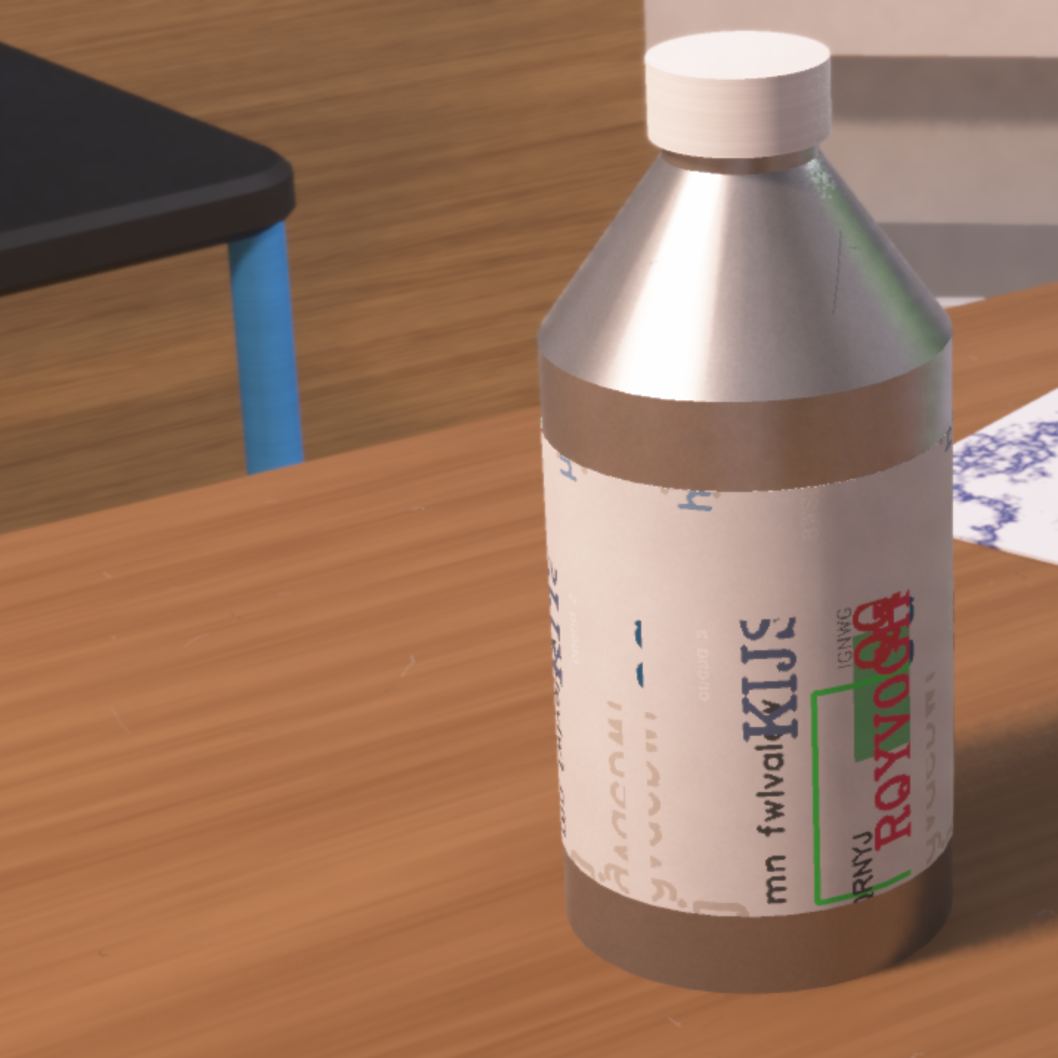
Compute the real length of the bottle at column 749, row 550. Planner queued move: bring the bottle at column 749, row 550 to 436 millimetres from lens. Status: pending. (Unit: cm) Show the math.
Distance ≈ 58.5 cm
Edges: (744, 31), (744, 992)
Apparent size = 992 − 31 = 961 px
Focal length ≈ 3510 px
True size = distance × apparent size / focal length = 58.5 × 961 / 3510 = 16.0 cm
